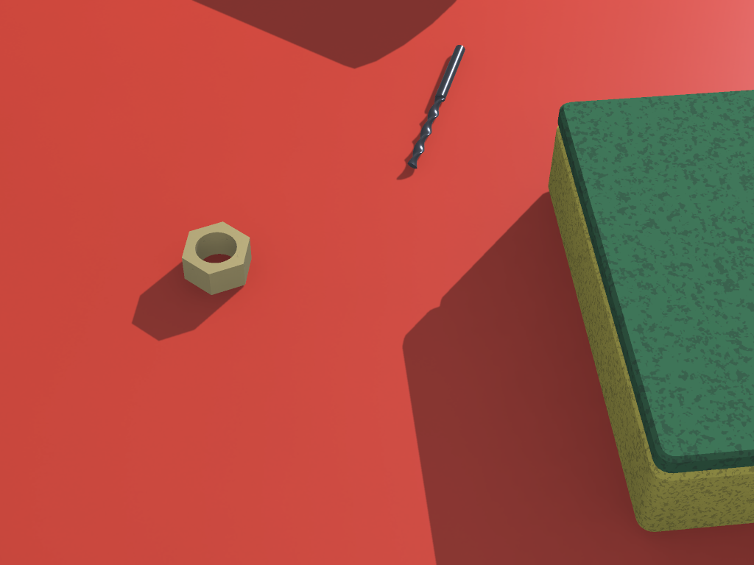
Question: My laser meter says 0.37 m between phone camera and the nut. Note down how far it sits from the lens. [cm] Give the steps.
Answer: Depth = 37.0 cm (from the question)
So the depth is 37.0 cm.
